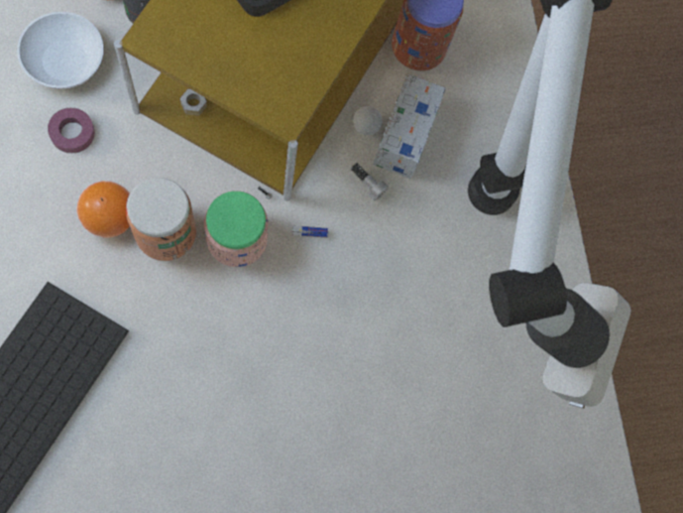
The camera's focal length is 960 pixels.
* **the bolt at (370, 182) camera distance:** 1379 mm.
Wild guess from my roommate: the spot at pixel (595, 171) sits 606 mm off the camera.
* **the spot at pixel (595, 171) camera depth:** 2245 mm.
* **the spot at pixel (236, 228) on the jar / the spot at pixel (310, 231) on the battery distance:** 134 mm.
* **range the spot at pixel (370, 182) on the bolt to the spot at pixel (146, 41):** 372 mm.
